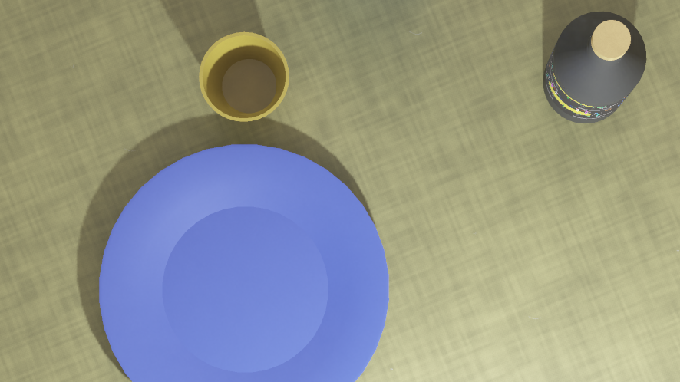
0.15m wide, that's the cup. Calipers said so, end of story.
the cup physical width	0.15m
